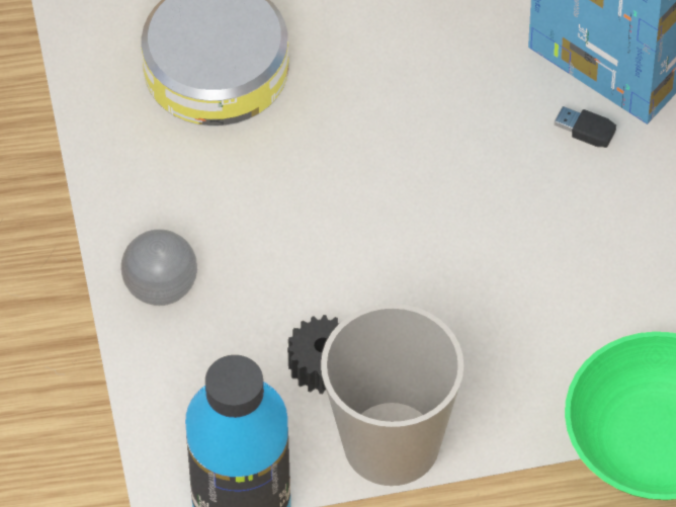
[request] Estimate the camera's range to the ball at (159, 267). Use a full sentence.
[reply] The camera is separated from the ball at (159, 267) by 207 centimetres.
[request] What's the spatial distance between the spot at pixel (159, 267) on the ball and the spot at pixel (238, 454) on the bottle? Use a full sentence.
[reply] The vector from the spot at pixel (159, 267) on the ball to the spot at pixel (238, 454) on the bottle has a length of 17 centimetres.
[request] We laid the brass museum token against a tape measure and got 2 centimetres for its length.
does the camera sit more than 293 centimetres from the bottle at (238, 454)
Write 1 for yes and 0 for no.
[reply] 0
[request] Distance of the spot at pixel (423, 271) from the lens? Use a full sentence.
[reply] The depth of the spot at pixel (423, 271) is 212 centimetres.
